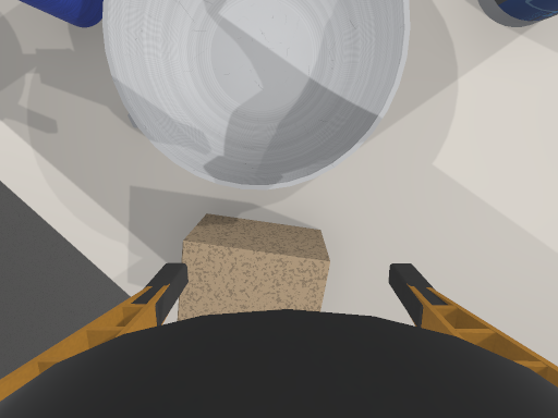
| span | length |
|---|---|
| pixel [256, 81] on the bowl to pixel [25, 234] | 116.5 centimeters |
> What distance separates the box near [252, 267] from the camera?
17.3 centimeters
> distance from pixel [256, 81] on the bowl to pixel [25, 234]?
116.5 centimeters
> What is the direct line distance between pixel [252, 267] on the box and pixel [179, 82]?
11.2 centimeters
